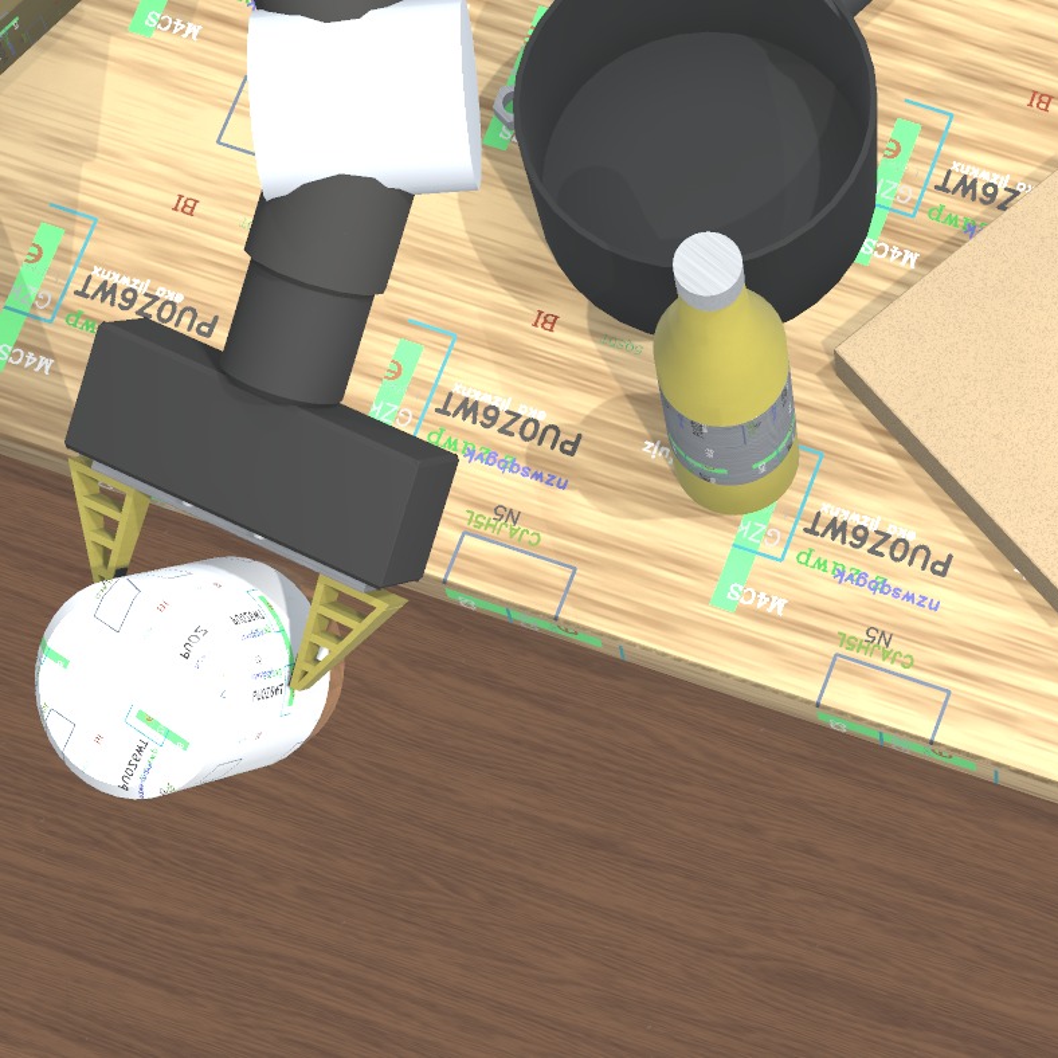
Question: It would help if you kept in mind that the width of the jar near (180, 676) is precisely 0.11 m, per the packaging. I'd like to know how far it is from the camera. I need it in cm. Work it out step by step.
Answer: True size = 11.0 cm, as given
Edge pixels: (41, 714), (301, 640)
Apparent size = √((301 - 41)² + (714 - 640)²) = 270 px
Focal length ≈ 4980 px
Distance from the camera = focal length · true size / apparent size = 4980 · 11.0 / 270 = 202.9 cm
